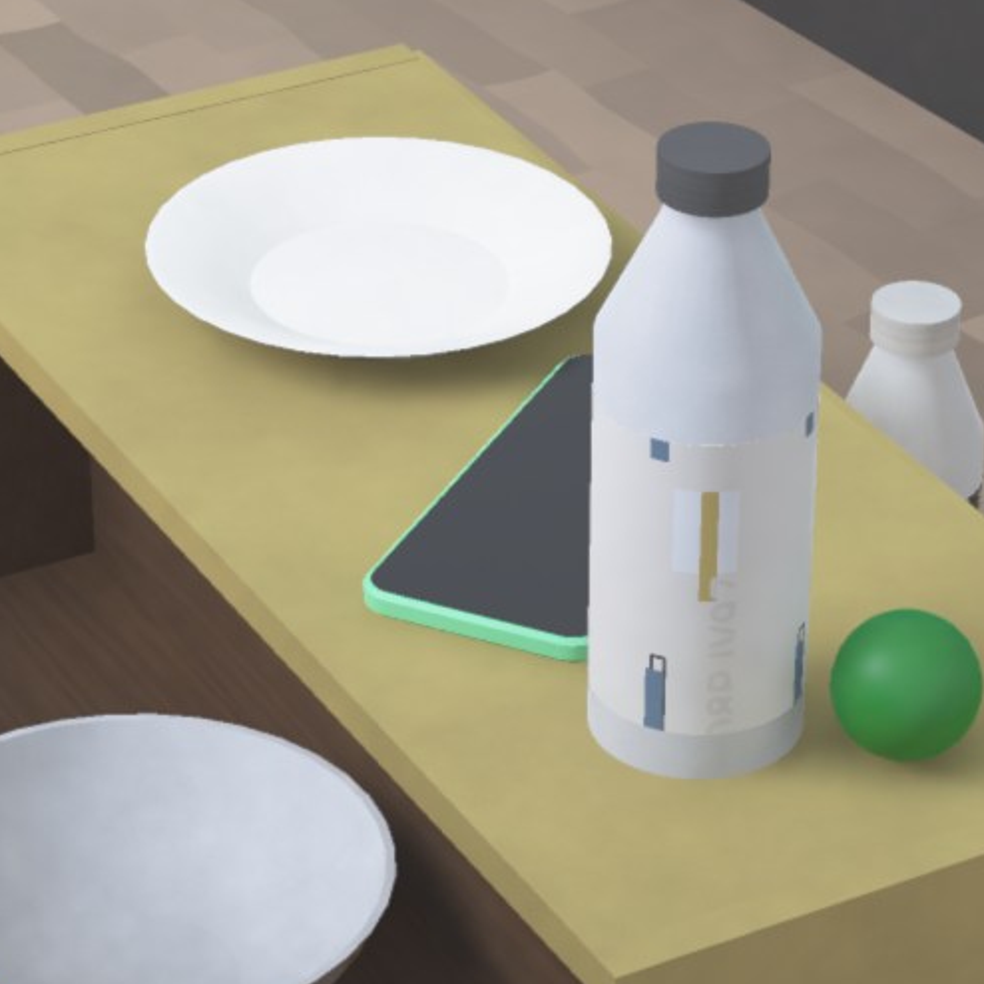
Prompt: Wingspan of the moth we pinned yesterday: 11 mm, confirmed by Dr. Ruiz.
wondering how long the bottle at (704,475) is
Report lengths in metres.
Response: around 0.19 m

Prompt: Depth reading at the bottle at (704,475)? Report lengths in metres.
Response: It's 1.21 m away.

